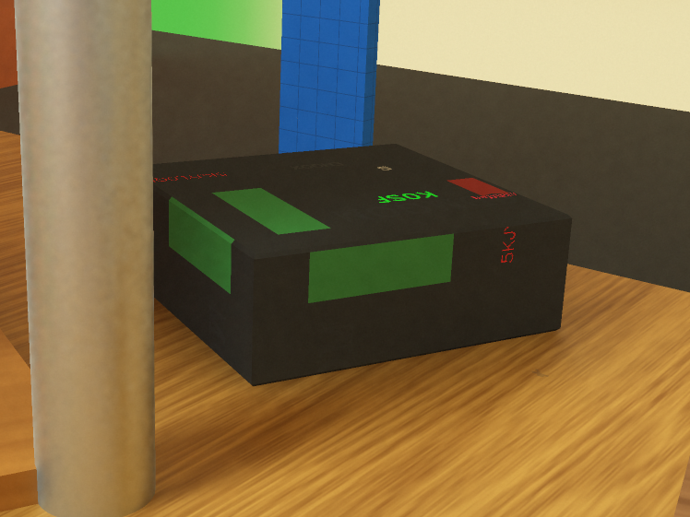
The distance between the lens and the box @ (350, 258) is 25 cm.
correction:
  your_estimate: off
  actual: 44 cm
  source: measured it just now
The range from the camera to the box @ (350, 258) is 44 cm.
